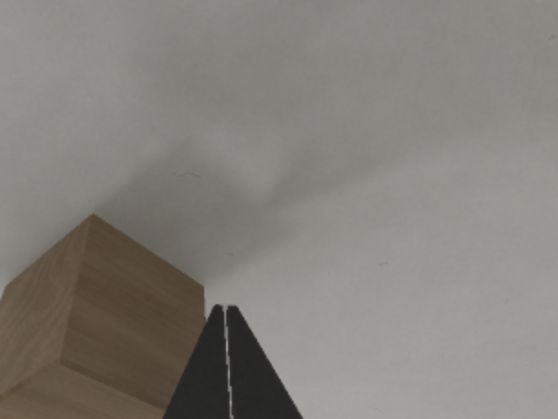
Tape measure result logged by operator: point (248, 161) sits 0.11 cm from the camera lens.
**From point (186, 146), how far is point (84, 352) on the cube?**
roughly 0.053 meters

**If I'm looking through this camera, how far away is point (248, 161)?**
That 0.11 cm doesn't fit this picture. I'd estimate 0.113 meters.

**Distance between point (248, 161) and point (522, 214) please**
It comes to 0.081 meters.

